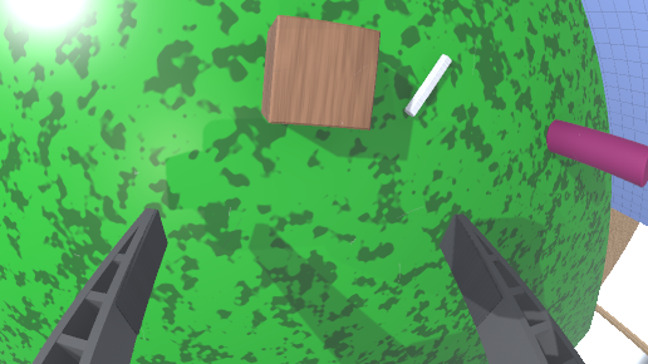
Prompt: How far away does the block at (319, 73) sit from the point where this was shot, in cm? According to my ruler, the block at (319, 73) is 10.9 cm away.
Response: 10.9 cm.

